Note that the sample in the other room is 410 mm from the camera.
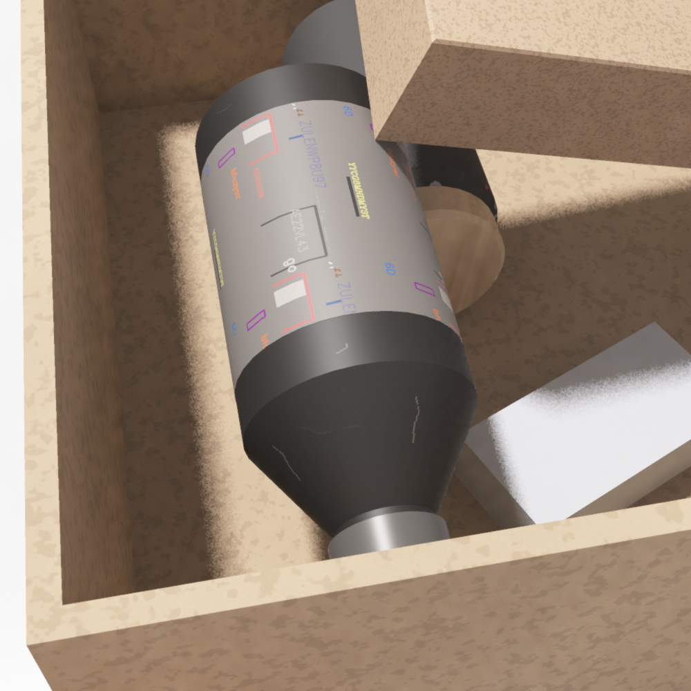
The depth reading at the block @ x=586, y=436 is 345 mm.
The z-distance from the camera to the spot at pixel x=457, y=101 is 298 mm.
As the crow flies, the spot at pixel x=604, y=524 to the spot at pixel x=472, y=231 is 162 mm.
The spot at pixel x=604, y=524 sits 218 mm from the camera.
